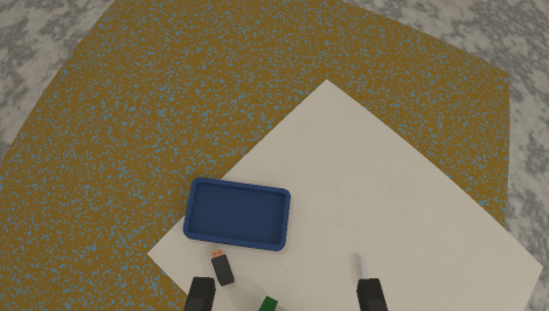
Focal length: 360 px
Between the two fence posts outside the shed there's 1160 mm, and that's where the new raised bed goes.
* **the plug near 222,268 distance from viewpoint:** 403 mm
